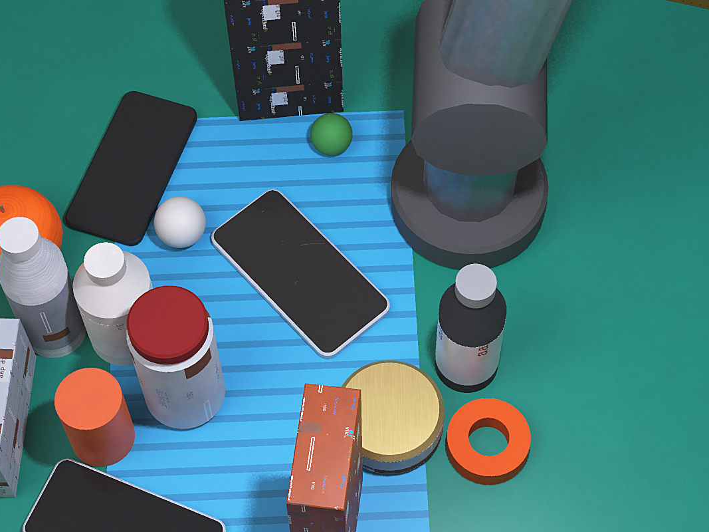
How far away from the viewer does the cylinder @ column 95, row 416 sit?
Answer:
121.8cm
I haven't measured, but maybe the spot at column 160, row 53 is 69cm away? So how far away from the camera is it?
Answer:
146.4cm
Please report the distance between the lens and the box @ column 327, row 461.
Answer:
109.1cm
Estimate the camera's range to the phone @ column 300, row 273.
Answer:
134.9cm
